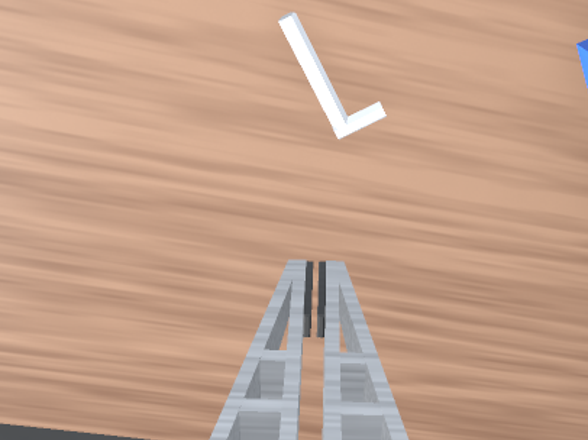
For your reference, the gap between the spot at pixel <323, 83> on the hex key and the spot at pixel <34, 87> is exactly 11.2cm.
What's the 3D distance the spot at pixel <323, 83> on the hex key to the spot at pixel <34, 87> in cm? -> I get 11.2cm.
